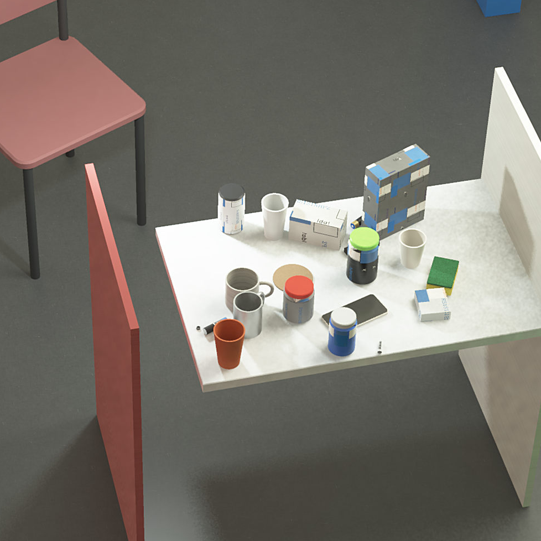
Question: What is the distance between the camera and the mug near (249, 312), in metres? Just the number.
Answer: 5.1

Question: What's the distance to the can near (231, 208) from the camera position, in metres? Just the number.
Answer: 5.4

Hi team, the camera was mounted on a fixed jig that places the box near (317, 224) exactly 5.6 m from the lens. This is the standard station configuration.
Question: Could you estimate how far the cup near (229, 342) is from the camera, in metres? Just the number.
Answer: 5.2

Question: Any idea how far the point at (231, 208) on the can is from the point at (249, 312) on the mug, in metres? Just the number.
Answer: 0.4

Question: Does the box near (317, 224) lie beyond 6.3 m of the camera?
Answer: no

